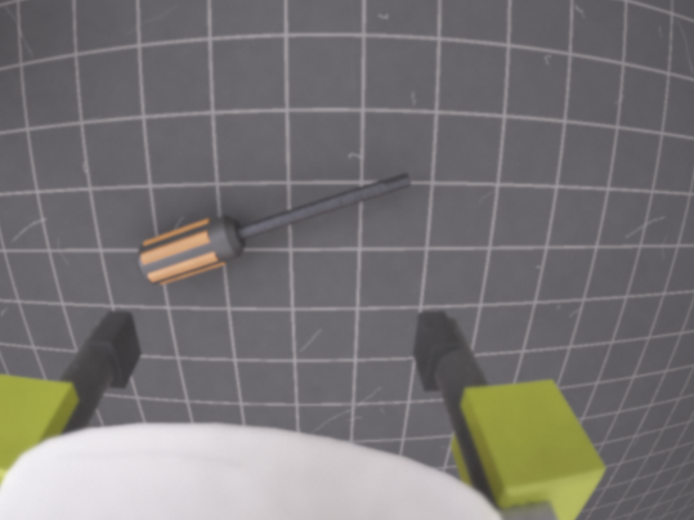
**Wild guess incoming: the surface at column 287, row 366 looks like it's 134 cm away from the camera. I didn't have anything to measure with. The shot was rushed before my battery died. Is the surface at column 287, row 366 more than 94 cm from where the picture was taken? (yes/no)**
no

